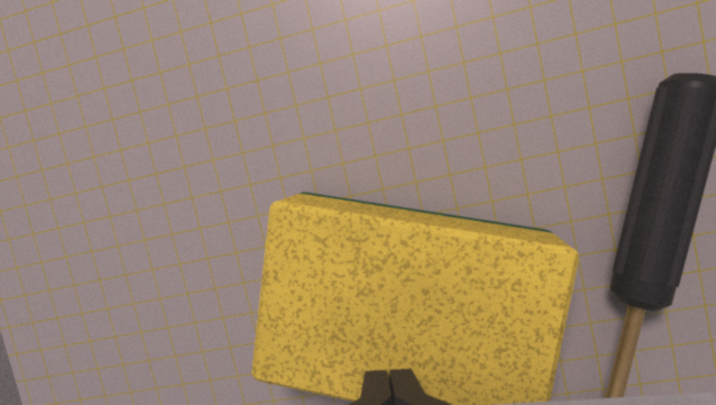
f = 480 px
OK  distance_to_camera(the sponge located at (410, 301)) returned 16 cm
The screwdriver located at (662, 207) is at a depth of 16 cm.
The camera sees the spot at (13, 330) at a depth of 23 cm.
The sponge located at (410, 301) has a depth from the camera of 16 cm.
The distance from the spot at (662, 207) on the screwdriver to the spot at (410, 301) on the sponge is 9 cm.
